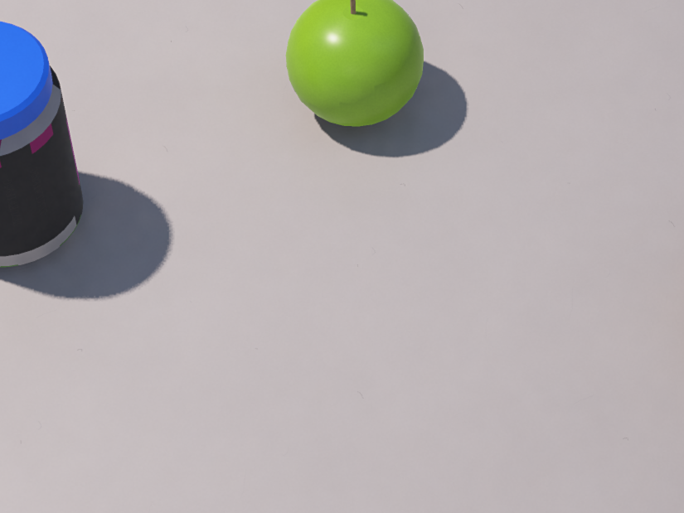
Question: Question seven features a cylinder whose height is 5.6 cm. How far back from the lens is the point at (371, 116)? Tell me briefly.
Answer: Looks like 98.8 cm.

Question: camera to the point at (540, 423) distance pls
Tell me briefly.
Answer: It's roughly 90.2 cm from the lens.

